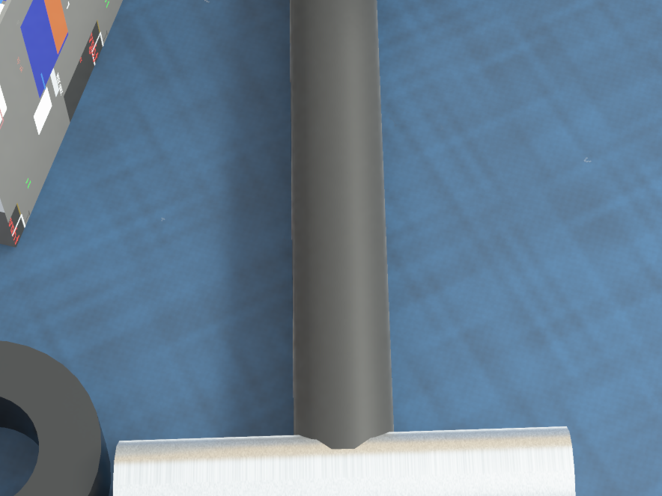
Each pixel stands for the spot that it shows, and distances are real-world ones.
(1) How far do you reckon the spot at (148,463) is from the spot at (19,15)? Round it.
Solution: 12 centimetres.
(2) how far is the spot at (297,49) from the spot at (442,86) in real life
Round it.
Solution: 5 centimetres.
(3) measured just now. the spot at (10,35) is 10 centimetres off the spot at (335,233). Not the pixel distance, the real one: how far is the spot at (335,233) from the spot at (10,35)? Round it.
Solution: 10 centimetres.
